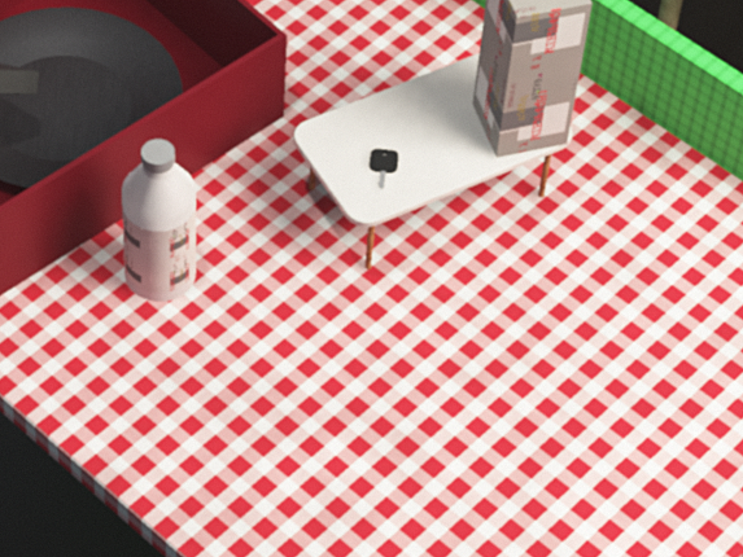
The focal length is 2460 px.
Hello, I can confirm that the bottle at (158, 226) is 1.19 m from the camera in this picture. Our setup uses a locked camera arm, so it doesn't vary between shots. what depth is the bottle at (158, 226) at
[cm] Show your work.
Depth ≈ 119.0 cm (given)
So the depth is 119.0 cm.
